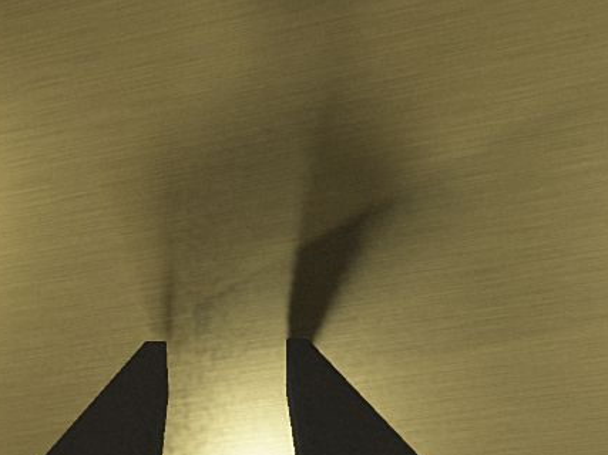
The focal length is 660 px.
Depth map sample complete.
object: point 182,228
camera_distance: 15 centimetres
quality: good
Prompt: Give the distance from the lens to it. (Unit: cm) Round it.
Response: 15 centimetres.

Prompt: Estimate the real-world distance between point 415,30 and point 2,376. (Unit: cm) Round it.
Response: About 13 centimetres.

